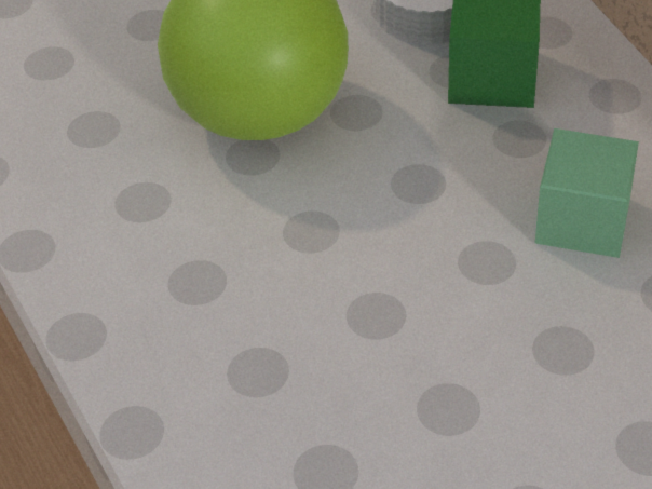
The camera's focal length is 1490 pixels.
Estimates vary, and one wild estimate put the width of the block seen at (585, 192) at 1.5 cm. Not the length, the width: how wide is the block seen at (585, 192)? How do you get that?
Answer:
Depth ≈ 43.9 cm
Edges: (541, 185), (629, 199)
Size in pixels = √((629 − 541)² + (199 − 185)²) = 89 px
Actual size = depth × size in pixels ÷ focal length = 43.9 × 89 ÷ 1490 = 2.6 cm
